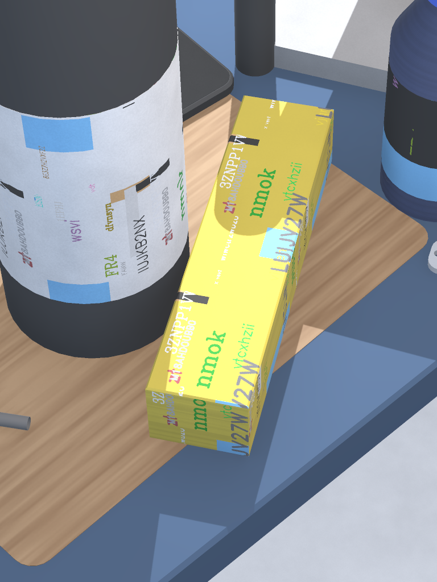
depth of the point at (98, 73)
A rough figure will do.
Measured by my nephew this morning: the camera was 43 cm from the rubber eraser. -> 64 cm
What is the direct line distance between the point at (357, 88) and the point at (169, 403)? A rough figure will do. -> 24 cm
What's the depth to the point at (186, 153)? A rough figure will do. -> 85 cm
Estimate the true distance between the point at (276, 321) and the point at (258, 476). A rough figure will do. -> 7 cm
